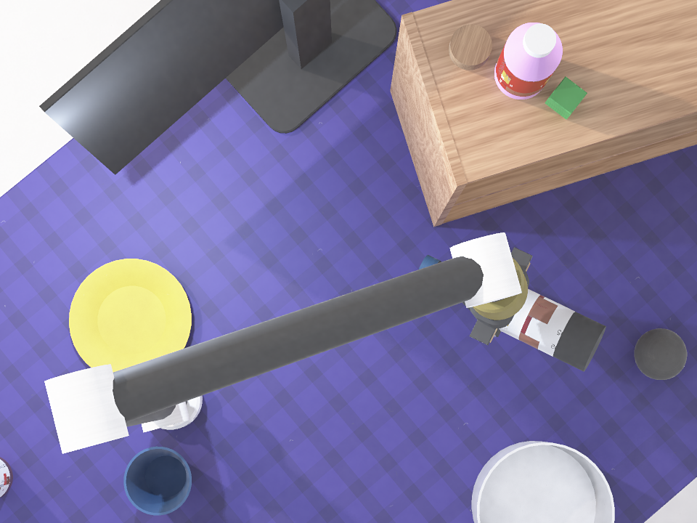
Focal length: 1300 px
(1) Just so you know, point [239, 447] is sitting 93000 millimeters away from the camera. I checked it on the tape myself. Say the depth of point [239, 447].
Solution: I think there's been a mix-up: it looks like 1696 millimeters, not 93000 millimeters.
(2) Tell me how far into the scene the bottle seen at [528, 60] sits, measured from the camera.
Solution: 1254 millimeters
